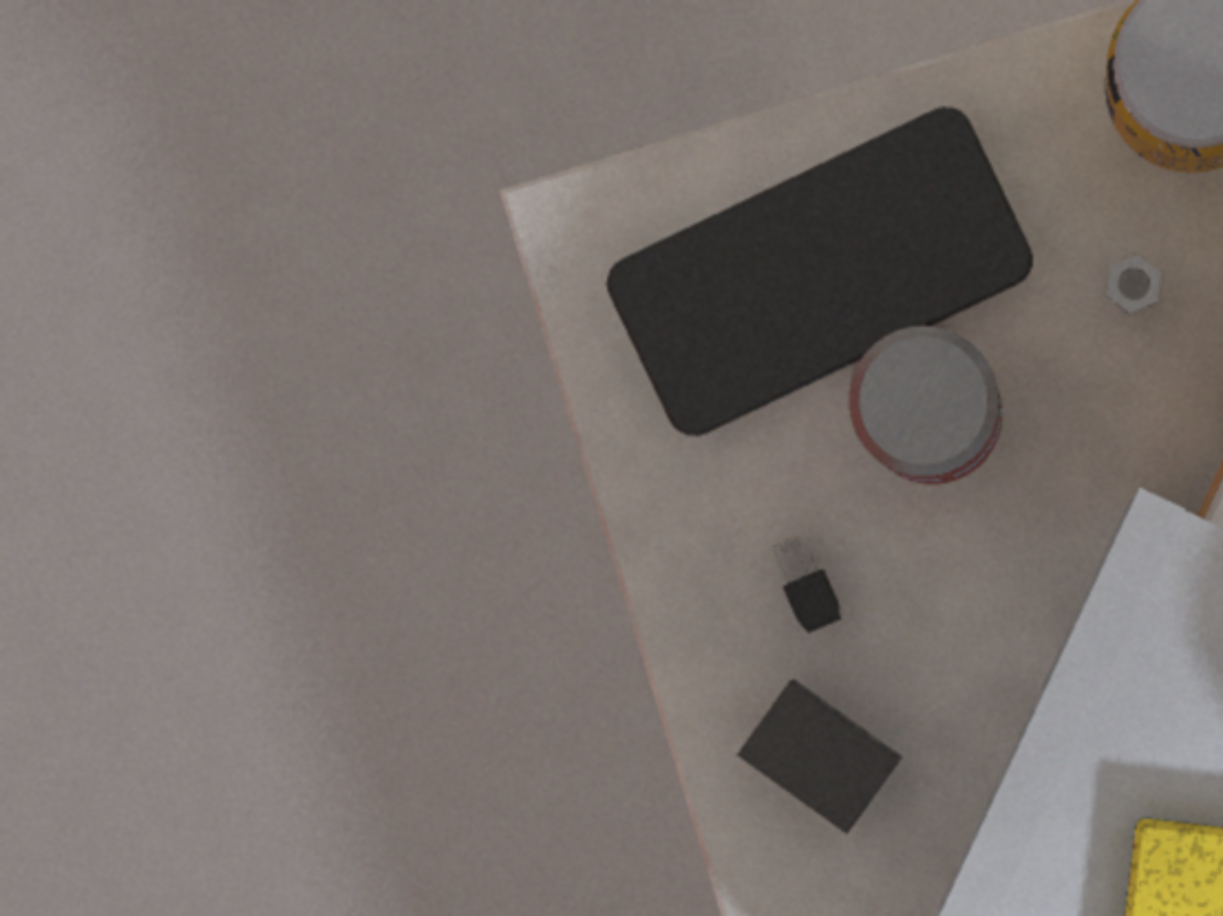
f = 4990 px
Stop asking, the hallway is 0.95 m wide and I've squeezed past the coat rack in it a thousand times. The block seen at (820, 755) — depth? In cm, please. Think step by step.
Actual span: about 5.1 cm
Edges: (764, 716), (875, 795)
Span in the image = sqrt((875 - 764)^2 + (795 - 716)^2) = 136 px
Depth = focal length * actual span / span in the image = 4990 * 5.1 / 136 = 187.1 cm
